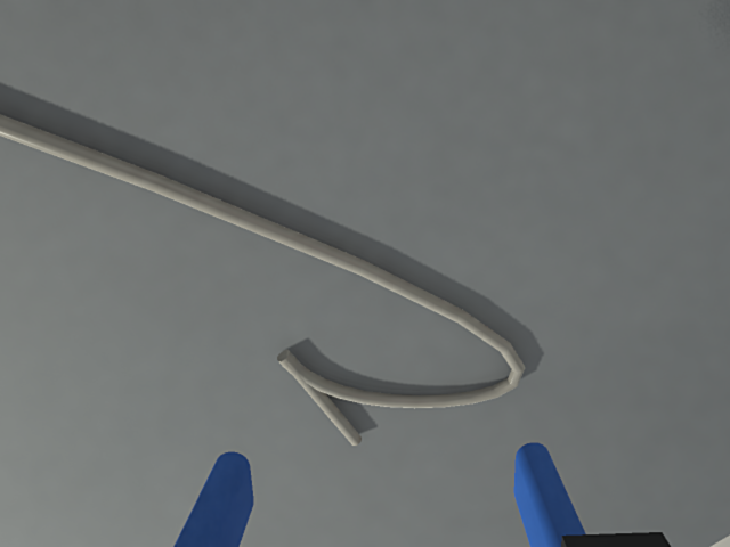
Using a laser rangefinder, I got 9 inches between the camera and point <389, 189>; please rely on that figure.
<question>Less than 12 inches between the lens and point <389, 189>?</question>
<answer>Yes</answer>
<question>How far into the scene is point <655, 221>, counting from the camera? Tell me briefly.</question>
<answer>Depth: 10 inches.</answer>
